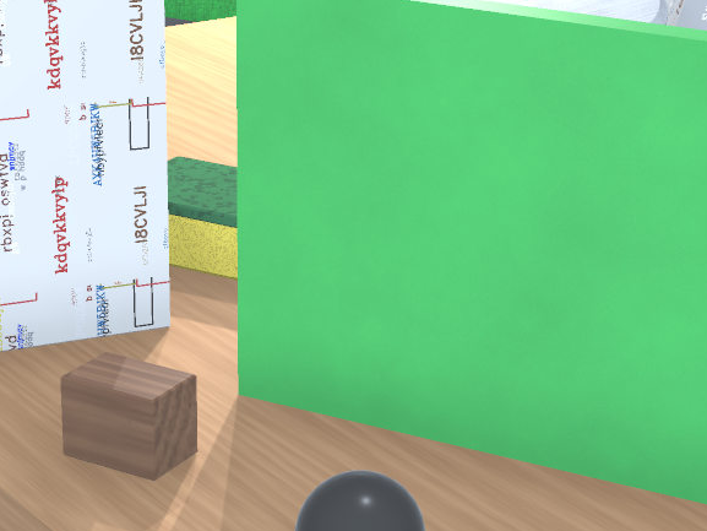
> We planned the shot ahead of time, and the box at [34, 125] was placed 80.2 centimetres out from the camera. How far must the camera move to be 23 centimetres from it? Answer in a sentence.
It works out to 57.2 centimetres.
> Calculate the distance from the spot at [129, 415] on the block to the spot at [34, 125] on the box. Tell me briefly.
14.5 centimetres
